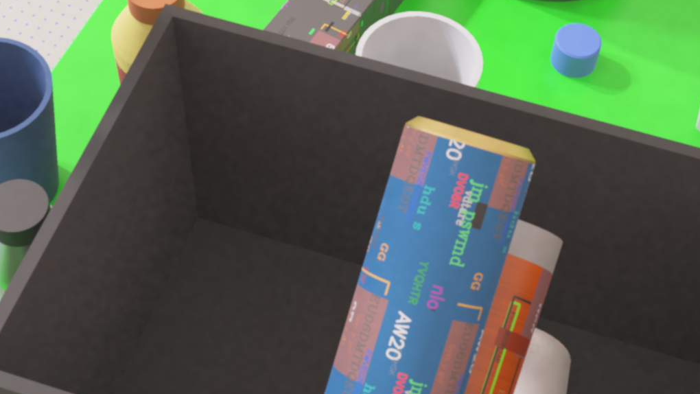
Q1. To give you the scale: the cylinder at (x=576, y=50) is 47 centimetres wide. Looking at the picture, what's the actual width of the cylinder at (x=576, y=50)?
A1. It looks closer to 2.8 centimetres, so I'd double-check that 47 centimetres.

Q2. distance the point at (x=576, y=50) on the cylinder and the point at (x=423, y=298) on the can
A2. Around 34.7 centimetres.

